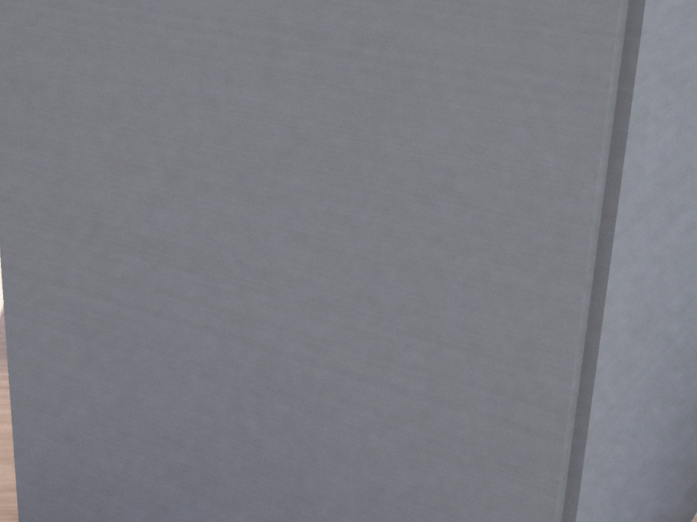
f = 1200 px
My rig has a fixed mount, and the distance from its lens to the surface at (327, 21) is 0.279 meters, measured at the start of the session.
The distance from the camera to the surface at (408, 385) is 0.297 meters.
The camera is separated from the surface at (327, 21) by 0.279 meters.
